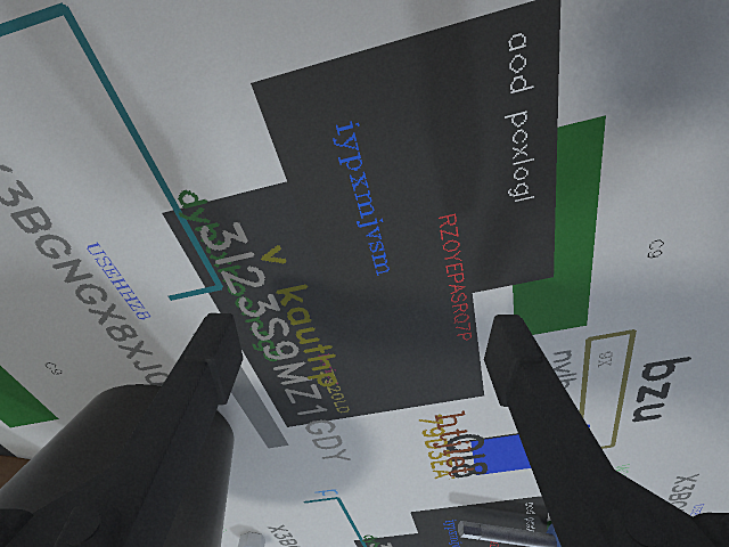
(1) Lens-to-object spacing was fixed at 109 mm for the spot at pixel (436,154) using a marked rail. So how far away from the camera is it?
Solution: It's 109 mm, as stated.
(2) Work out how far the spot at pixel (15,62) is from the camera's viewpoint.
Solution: 96 mm.
